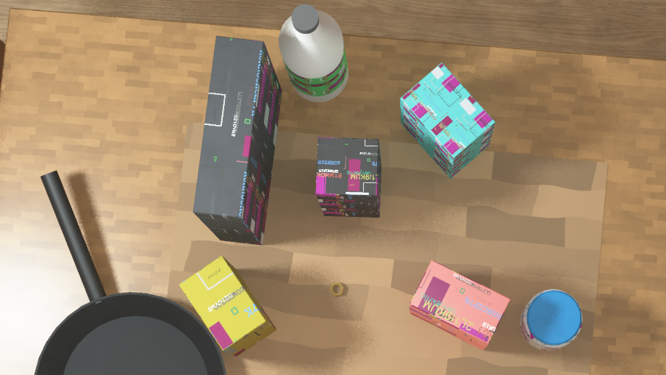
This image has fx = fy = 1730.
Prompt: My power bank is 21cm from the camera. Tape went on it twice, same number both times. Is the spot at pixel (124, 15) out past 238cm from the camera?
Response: Yes.

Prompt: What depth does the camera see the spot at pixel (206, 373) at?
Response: 218cm.

